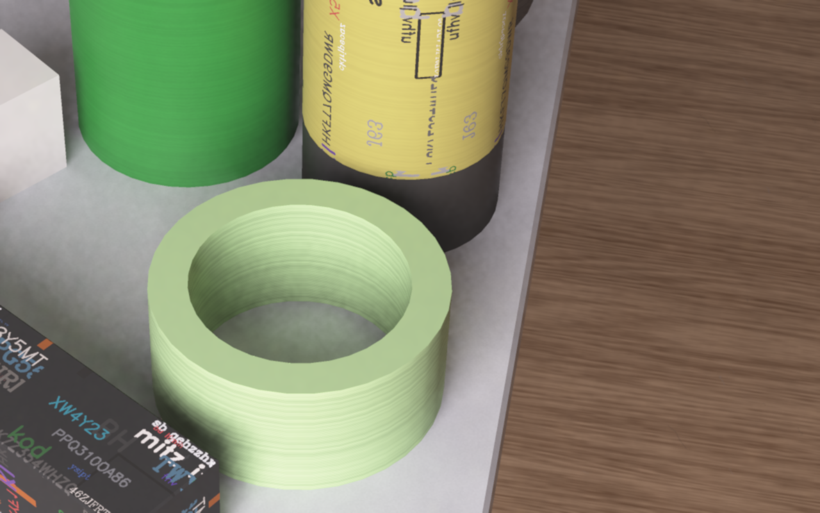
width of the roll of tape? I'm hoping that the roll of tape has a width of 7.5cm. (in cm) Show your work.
Distance ≈ 74.4 cm
Edges: (150, 334), (448, 334)
Apparent size = 448 - 150 = 298 px
Focal length ≈ 2220 px
Real size = distance · apparent size / focal length = 74.4 · 298 / 2220 = 10.0 cm
